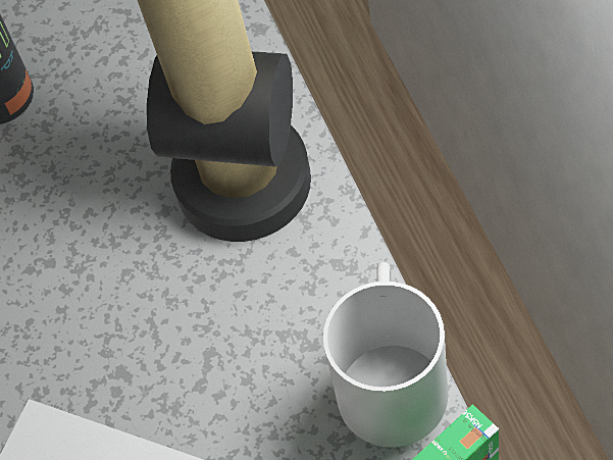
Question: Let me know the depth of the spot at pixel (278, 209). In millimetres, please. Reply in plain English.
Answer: Relative to the camera, the spot at pixel (278, 209) sits at a depth of 1212mm.

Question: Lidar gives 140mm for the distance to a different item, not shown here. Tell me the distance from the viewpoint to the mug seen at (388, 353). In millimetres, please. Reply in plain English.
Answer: The distance from the camera to the mug seen at (388, 353) is 1166mm.

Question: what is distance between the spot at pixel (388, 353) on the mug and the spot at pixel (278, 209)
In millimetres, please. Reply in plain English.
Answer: As the crow flies, the spot at pixel (388, 353) on the mug to the spot at pixel (278, 209) is 153mm.

